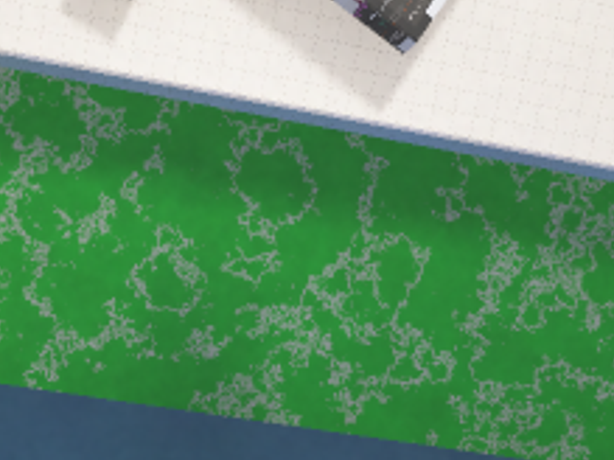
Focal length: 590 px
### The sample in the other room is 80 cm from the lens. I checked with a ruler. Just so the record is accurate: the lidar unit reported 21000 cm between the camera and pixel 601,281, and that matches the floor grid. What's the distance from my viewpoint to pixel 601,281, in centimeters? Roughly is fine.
21000 cm can't be right. It looks like about 114 cm.

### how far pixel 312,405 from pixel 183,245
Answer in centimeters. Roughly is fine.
36 cm

